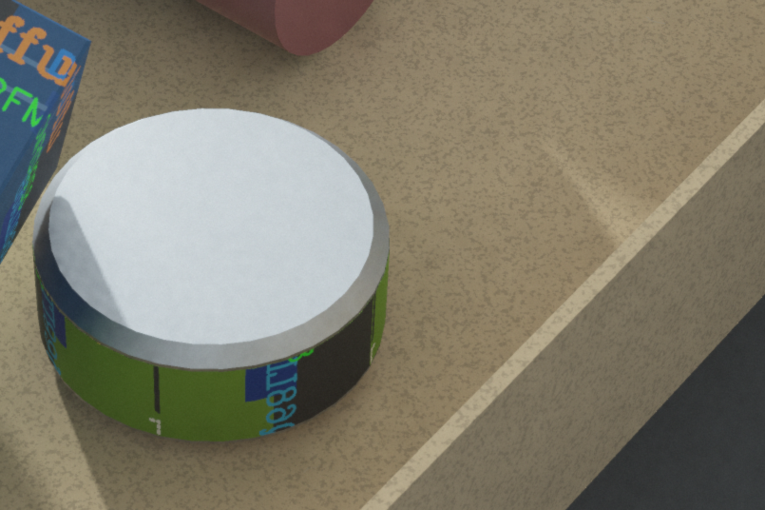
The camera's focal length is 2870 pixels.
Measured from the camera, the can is 67 cm away.
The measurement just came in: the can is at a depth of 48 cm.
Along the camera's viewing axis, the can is 48 cm out.
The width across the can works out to 6 cm.
